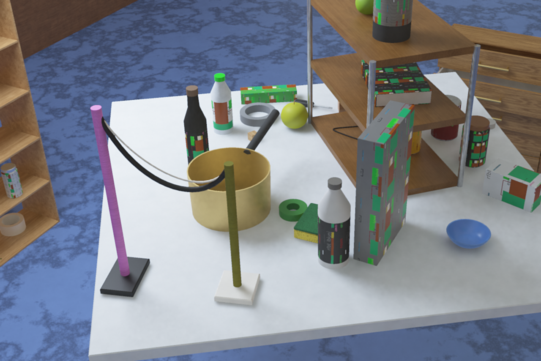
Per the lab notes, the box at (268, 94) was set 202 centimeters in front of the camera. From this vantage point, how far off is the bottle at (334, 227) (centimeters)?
140 centimeters
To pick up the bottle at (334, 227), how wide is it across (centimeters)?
6 centimeters
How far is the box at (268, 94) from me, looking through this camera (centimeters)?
202 centimeters
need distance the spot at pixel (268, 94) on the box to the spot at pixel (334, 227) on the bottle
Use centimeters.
71 centimeters
